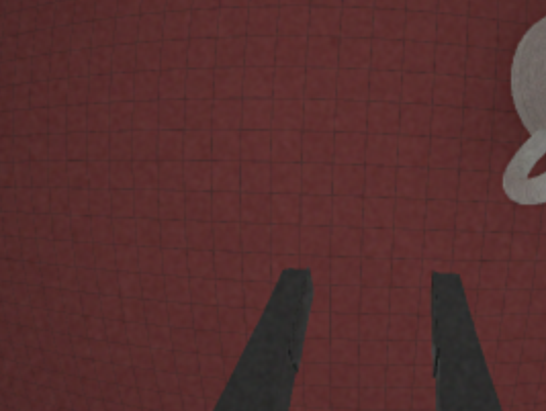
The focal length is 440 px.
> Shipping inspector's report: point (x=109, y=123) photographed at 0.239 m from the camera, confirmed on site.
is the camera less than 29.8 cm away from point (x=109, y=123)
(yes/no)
Yes
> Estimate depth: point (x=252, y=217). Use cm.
~23.1 cm
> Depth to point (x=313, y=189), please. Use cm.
~22.1 cm
